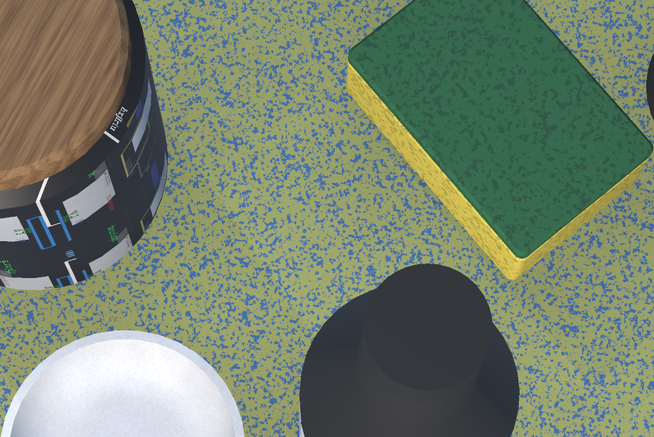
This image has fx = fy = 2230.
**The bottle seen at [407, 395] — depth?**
526 mm

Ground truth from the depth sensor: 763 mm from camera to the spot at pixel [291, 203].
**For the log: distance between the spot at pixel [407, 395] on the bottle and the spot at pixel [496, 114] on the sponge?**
221 mm

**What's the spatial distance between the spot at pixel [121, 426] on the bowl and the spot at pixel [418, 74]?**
152 mm

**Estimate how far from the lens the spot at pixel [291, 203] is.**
763 mm

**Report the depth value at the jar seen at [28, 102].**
627 mm

